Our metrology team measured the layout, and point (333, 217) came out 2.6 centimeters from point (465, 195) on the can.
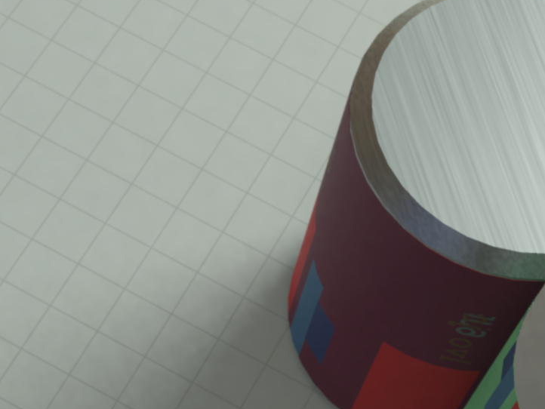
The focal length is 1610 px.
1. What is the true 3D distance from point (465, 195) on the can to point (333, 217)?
2.6 centimeters
